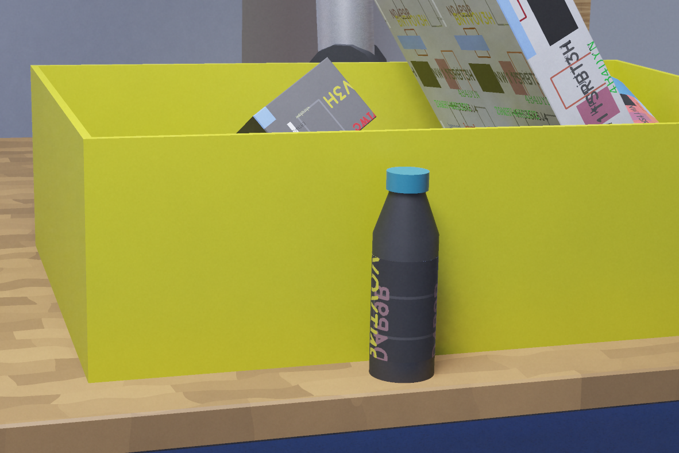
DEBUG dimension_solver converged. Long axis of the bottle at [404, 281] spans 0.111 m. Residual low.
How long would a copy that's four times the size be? 0.444 m.
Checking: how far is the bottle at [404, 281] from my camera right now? 0.726 m.
